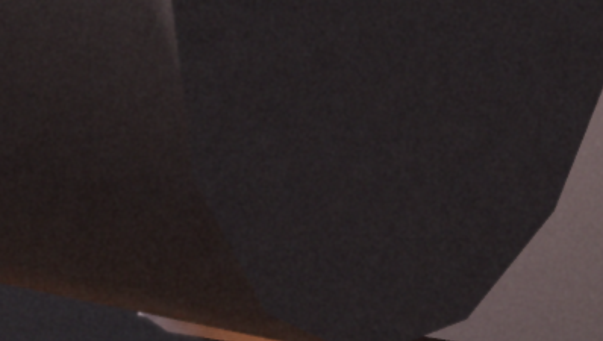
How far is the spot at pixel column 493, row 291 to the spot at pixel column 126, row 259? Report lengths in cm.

13.1

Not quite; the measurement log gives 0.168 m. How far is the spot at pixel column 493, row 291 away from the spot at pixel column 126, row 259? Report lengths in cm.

16.8

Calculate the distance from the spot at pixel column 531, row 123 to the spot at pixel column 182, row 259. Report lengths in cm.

8

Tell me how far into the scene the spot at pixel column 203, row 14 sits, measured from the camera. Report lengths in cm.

44.7

